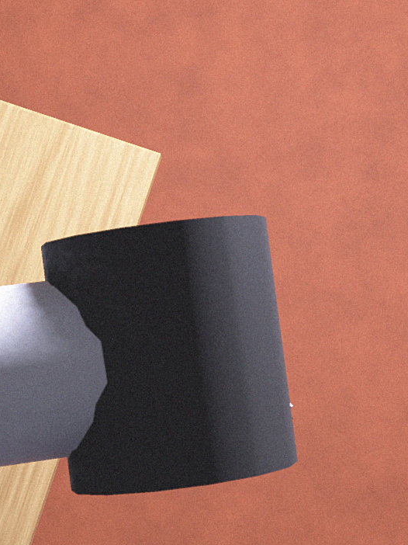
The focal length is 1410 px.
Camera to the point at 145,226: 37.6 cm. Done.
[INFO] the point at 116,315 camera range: 37.7 cm
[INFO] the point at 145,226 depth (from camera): 37.6 cm
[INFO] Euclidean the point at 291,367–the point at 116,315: 139.6 cm
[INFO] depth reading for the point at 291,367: 176.3 cm
